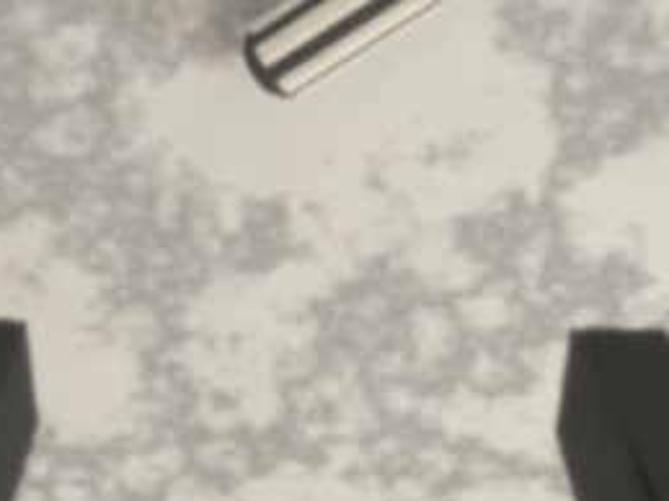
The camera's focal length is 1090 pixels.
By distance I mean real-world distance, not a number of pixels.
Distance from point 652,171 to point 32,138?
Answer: 16 centimeters
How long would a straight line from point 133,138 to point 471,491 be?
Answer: 15.9 centimeters
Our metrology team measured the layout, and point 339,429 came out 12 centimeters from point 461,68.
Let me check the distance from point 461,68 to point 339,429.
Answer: 12 centimeters
